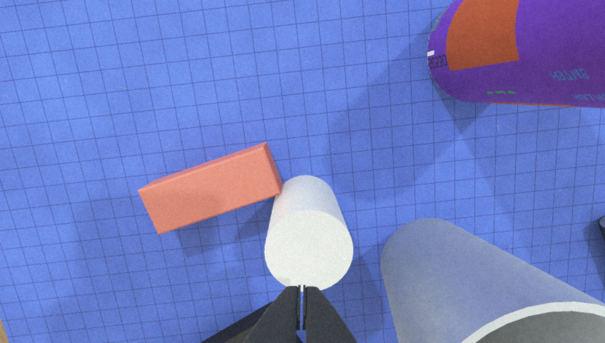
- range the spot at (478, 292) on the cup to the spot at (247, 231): 5 inches
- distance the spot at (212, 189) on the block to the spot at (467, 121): 5 inches
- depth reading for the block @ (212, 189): 6 inches
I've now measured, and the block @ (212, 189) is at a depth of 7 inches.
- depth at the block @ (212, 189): 7 inches
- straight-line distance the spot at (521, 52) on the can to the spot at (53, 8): 9 inches
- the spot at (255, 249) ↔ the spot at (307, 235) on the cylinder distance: 3 inches
